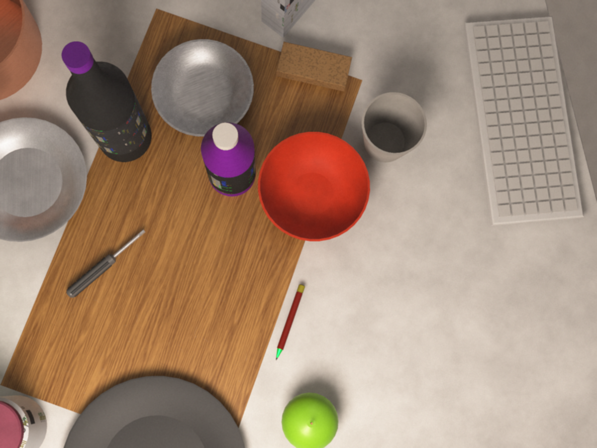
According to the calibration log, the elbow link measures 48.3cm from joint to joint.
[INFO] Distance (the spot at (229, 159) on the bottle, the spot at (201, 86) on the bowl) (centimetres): 21.5
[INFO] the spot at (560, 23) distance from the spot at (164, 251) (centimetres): 133.8
